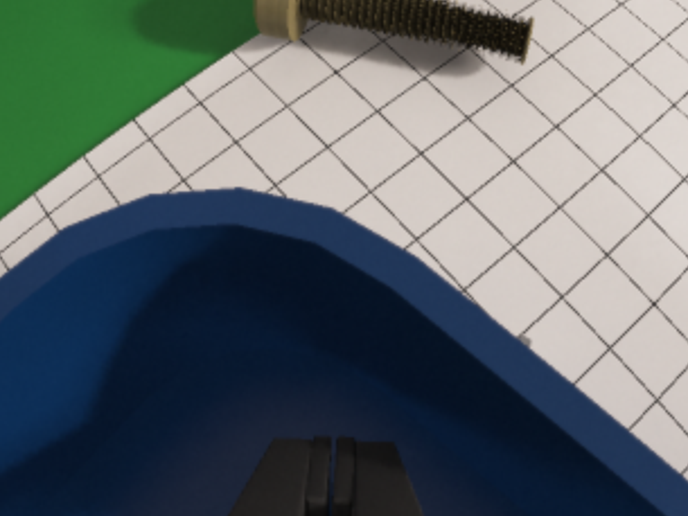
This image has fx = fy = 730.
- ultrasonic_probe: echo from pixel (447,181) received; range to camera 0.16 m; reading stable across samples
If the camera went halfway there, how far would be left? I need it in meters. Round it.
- 0.08 m
